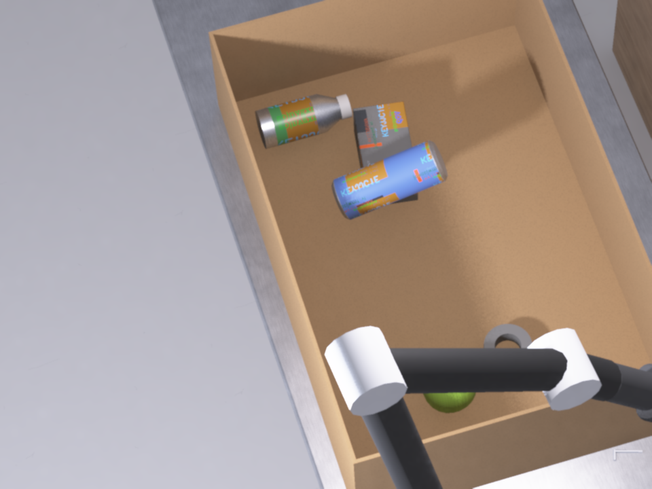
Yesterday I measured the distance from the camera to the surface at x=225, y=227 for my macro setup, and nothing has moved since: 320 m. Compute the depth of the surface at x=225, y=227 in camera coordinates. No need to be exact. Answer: About 4.3 m, going by the photo. Is 320 m a typo?
